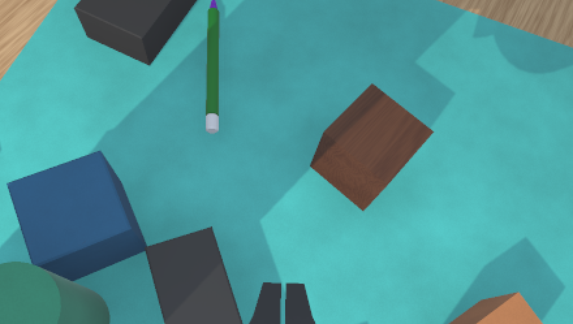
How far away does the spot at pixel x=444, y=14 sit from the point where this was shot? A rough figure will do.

about 37 centimetres

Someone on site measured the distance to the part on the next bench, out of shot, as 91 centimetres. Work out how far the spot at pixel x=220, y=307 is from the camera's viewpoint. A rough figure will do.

about 22 centimetres

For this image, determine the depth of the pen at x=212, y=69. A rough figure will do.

about 30 centimetres

